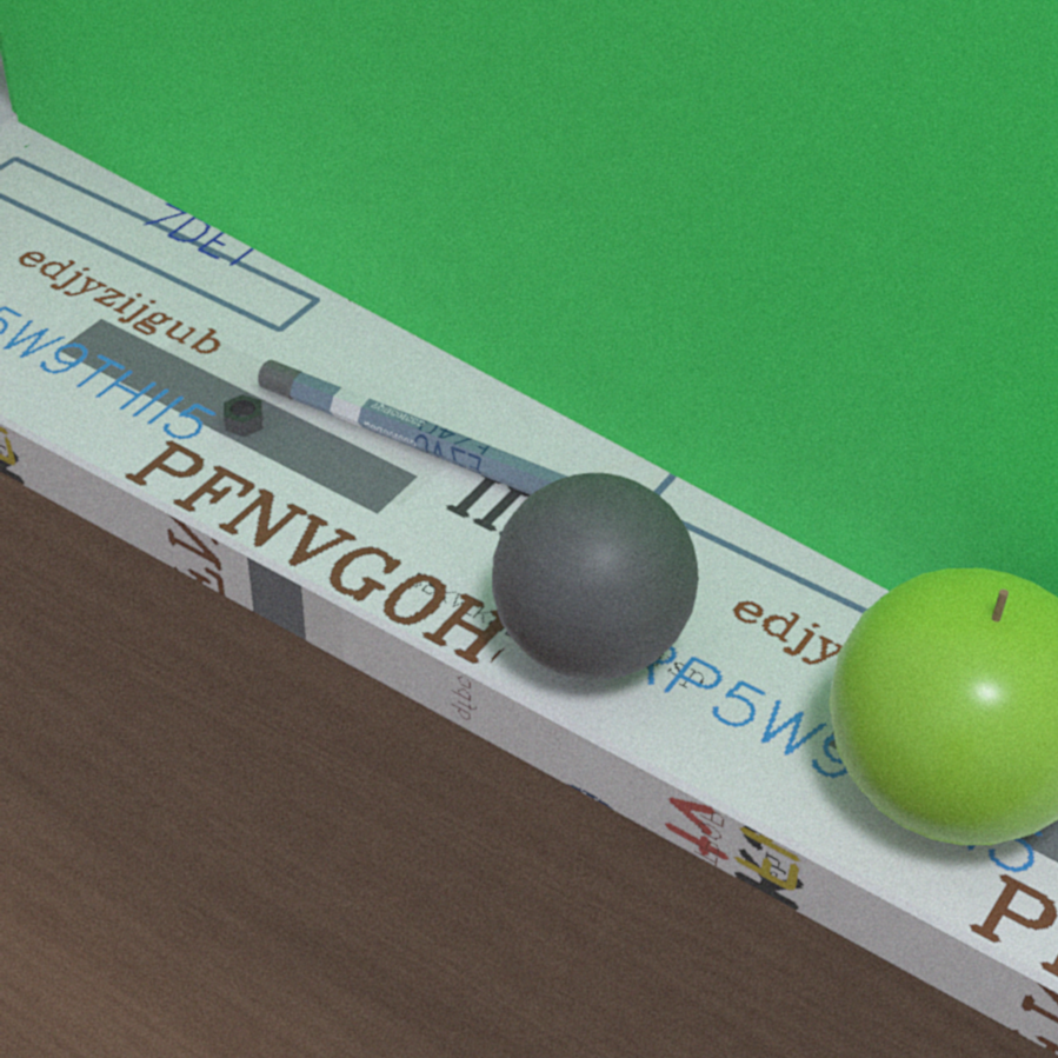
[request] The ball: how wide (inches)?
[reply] About 2.4 inches.
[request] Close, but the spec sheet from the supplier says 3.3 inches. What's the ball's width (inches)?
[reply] 3.3 inches.
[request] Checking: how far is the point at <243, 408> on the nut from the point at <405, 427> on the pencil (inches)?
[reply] About 3.2 inches.
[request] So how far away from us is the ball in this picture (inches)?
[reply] About 29 inches.
